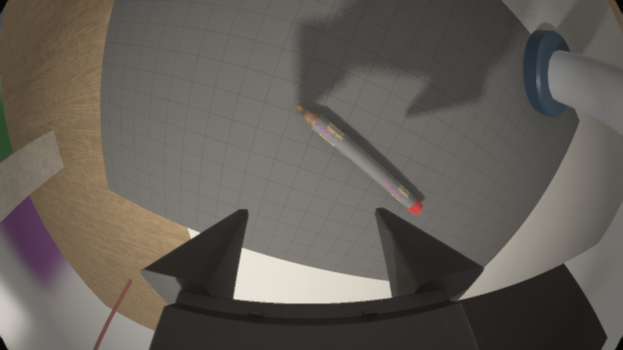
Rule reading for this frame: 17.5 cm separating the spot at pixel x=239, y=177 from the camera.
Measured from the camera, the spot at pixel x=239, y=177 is 17.5 cm away.
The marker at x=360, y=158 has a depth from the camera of 15.2 cm.
